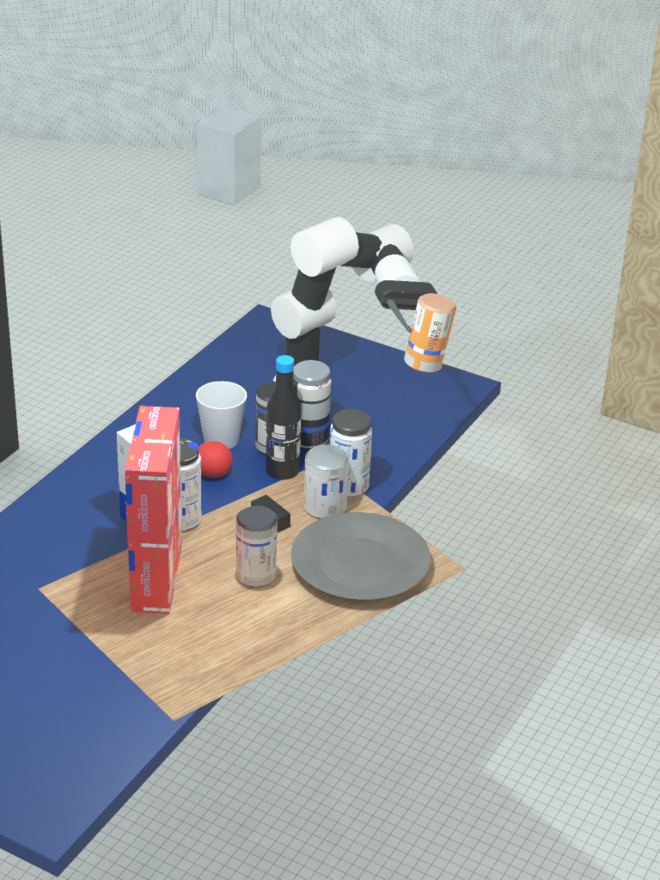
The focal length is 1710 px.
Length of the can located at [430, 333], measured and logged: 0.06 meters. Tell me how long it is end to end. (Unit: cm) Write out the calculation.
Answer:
Actual span = 6.0 cm (given)
There's nothing to calculate: the length is 6.0 cm.
